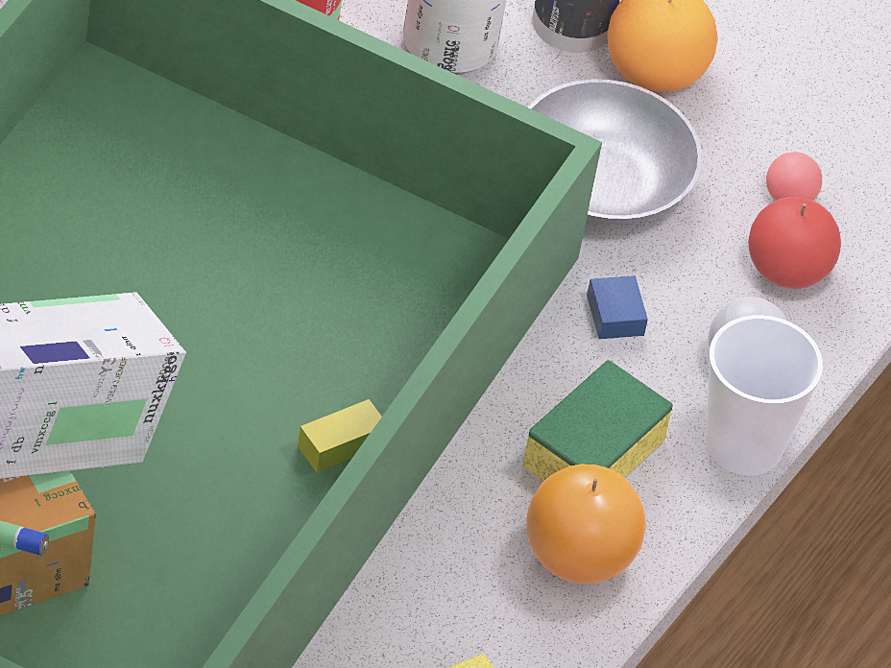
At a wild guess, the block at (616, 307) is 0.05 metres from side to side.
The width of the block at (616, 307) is 0.04 metres.
